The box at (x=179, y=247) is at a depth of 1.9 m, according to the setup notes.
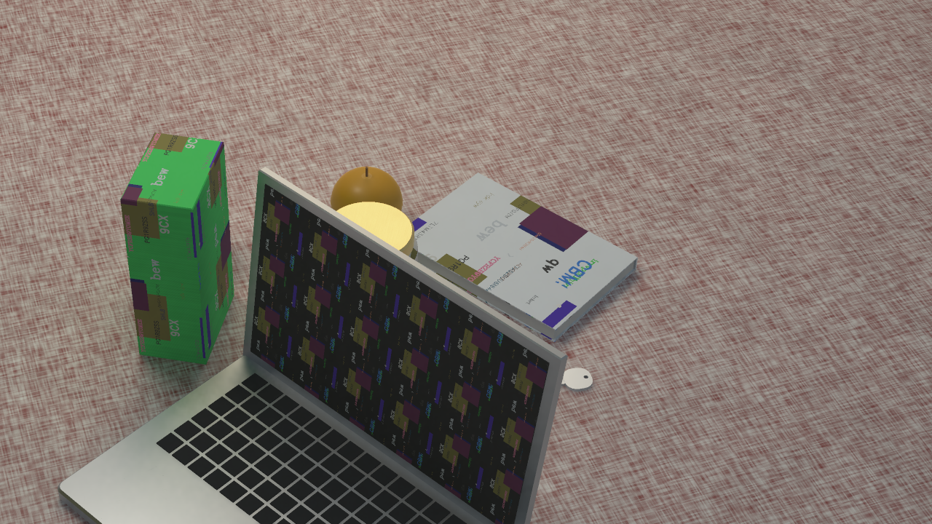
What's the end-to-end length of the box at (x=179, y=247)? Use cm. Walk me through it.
Distance from the camera = 190.0 cm (your figure)
Endpoints: (169, 134), (185, 361)
Span in pixels = sqrt((185 - 169)^2 + (361 - 134)^2) = 228 px
Focal length: about 1660 px
Physical span = distance from the camera * span in pixels / focal length = 190.0 * 228 / 1660 = 26.1 cm
